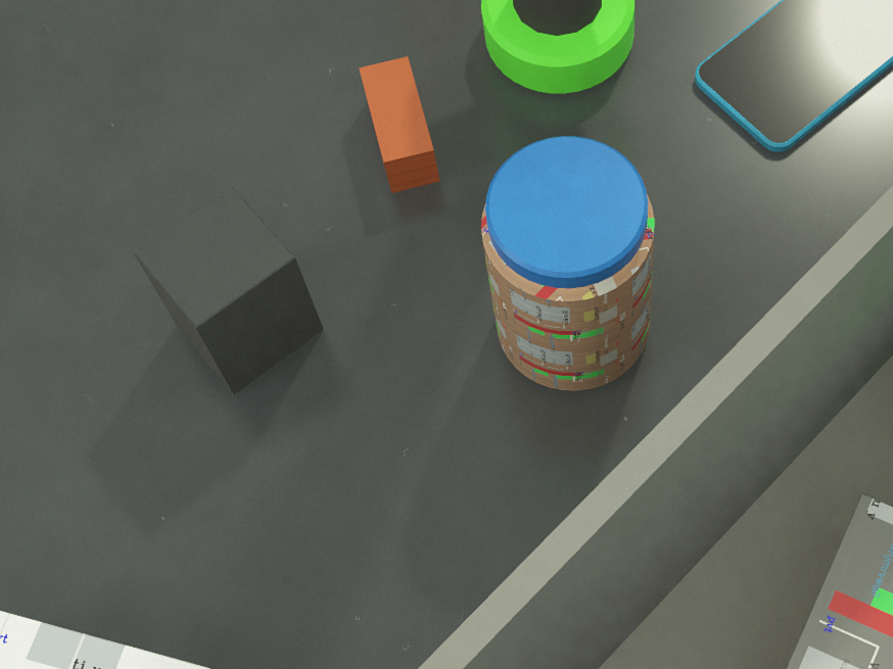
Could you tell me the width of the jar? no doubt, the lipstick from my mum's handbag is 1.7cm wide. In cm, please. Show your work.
Distance ≈ 77.4 cm
Endpoints: (486, 263), (652, 263)
Apparent span = 652 - 486 = 166 px
Focal length ≈ 1560 px
Actual span = distance * apparent span / focal length = 77.4 * 166 / 1560 = 8.2 cm
